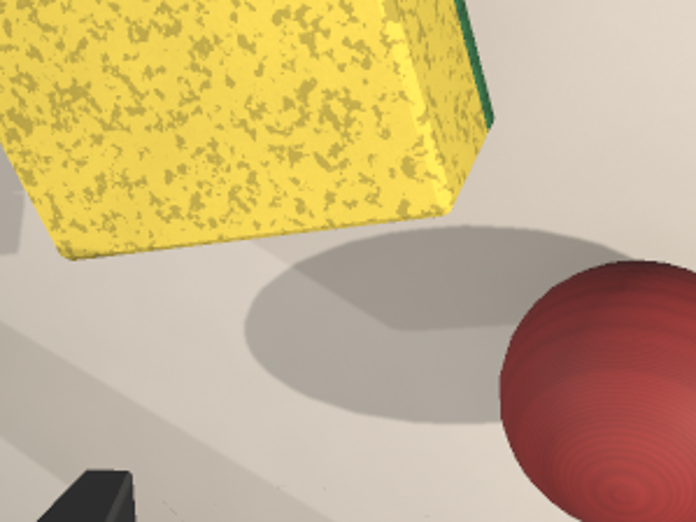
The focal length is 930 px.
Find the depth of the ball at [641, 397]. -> 16.7 cm
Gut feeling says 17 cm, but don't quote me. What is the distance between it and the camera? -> 16.7 cm
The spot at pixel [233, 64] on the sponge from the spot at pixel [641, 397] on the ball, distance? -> 9.5 cm
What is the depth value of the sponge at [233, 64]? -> 16.8 cm
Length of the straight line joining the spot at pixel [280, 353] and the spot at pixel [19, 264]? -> 8.4 cm
